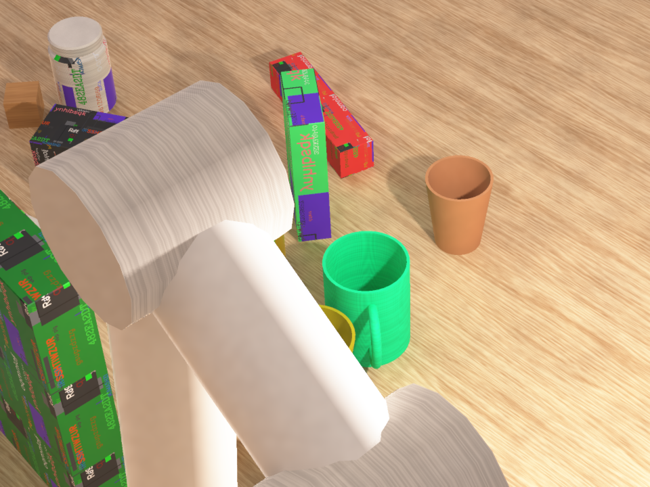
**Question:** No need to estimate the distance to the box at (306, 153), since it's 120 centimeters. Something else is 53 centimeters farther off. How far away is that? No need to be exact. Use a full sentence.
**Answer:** That would be 173 centimeters.

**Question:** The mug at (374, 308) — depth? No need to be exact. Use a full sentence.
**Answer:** The camera sees the mug at (374, 308) at a depth of 111 centimeters.

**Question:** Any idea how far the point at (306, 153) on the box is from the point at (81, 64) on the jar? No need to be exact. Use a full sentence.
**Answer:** The point at (306, 153) on the box and the point at (81, 64) on the jar are 26 centimeters apart.

